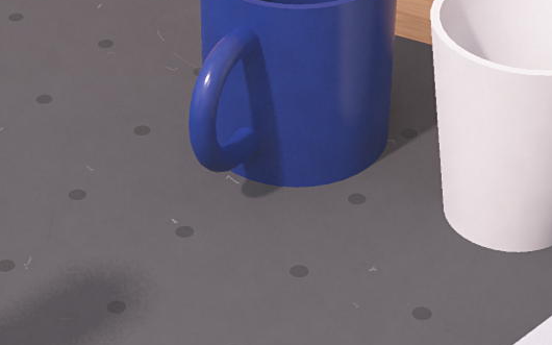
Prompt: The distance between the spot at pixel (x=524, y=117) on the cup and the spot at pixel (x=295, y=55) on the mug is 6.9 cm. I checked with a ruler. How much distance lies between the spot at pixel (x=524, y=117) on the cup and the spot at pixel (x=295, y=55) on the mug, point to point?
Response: 6.9 cm

